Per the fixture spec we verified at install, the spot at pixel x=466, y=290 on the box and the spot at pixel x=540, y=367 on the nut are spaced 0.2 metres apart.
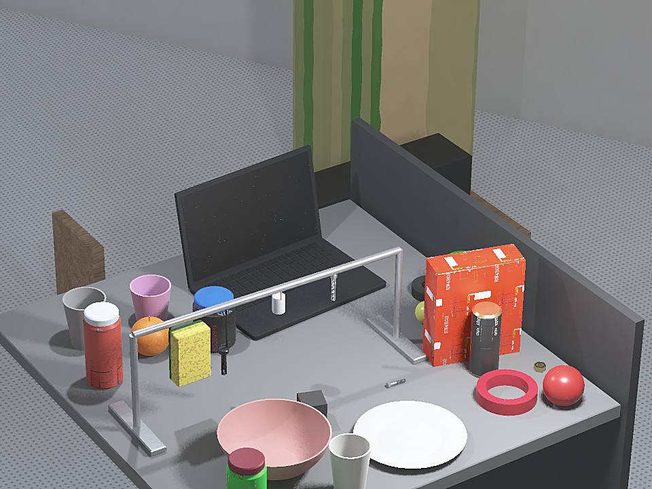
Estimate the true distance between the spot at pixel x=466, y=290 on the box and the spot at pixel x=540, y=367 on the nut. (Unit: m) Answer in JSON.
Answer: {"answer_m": 0.2}
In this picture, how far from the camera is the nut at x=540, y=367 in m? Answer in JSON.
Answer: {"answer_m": 4.01}
